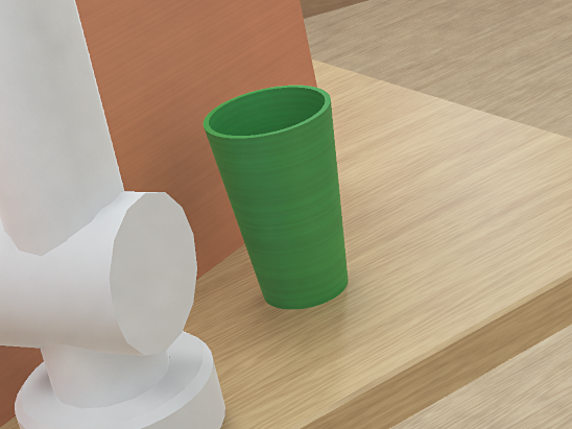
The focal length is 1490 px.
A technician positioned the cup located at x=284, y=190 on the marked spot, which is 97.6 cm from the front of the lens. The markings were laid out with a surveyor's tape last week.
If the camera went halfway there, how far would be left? 48.8 cm
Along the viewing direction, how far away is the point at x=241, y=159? 96.9 cm
